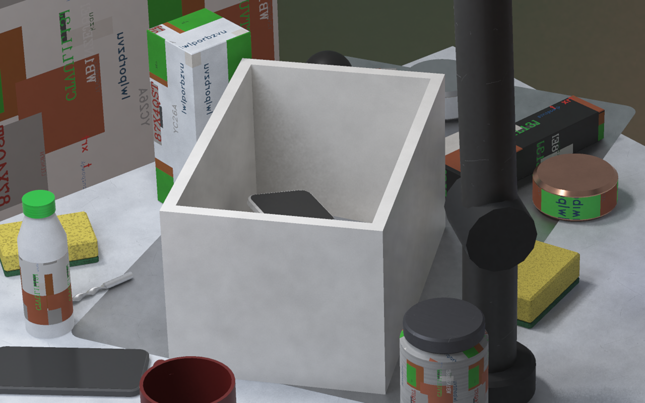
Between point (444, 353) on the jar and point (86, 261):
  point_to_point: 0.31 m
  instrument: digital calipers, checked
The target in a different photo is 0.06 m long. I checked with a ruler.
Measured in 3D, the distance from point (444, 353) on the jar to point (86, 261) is 0.31 m.
